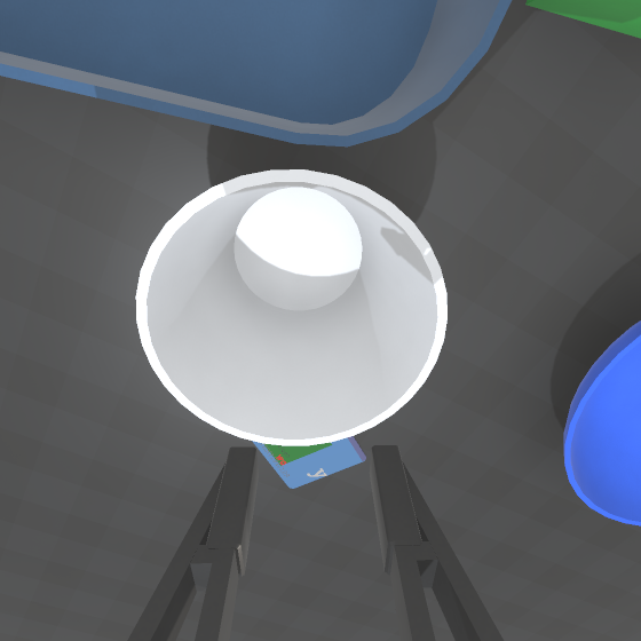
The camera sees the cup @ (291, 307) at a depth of 0.202 meters.
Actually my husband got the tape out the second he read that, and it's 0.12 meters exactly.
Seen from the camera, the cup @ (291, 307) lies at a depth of 0.12 meters.
